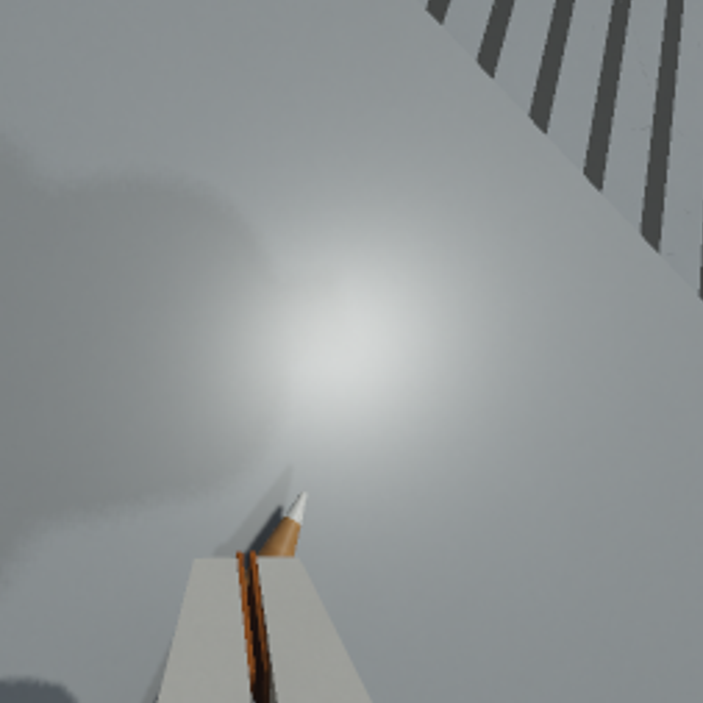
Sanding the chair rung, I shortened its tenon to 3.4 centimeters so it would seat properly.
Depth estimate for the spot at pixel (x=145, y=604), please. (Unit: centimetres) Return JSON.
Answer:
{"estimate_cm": 15.7}
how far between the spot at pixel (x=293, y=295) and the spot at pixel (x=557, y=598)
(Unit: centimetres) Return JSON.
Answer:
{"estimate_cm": 9.8}
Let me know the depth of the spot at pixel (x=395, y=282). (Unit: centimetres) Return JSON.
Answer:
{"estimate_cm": 20.8}
